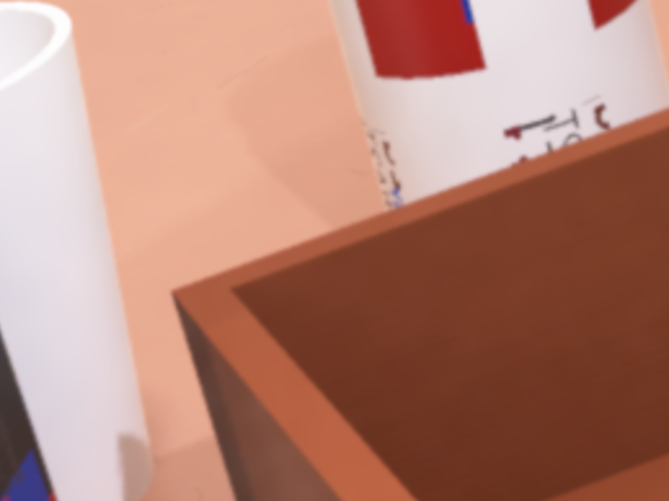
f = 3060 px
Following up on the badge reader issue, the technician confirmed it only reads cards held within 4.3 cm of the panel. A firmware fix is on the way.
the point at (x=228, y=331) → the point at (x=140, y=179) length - 33.1 cm
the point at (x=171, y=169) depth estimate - 93.7 cm
